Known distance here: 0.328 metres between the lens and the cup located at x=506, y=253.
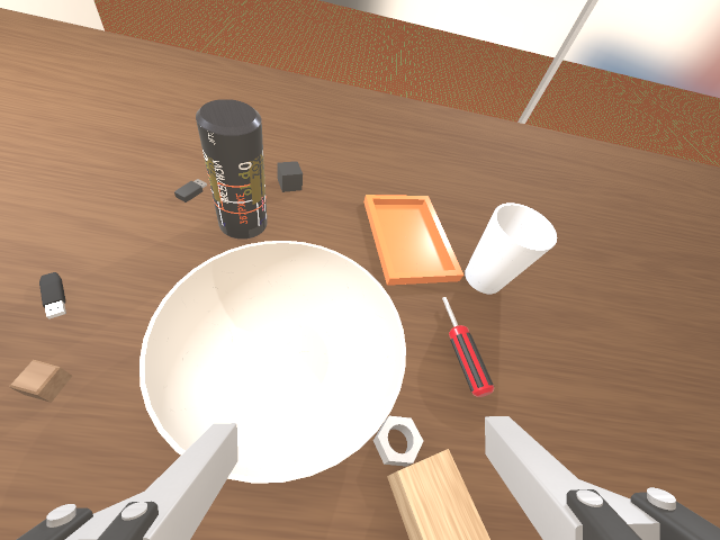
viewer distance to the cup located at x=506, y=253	0.328 metres.
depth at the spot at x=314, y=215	0.417 metres.
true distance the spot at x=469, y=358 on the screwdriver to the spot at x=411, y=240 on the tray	0.165 metres.
